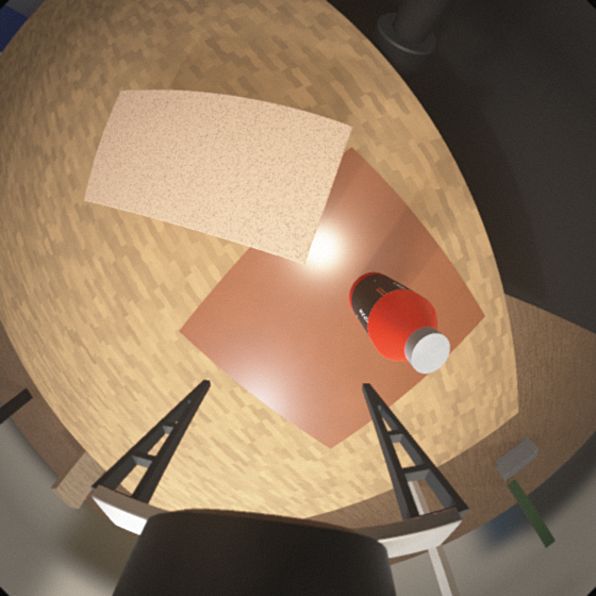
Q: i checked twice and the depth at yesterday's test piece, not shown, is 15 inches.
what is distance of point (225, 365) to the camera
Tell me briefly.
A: About 13.1 inches.
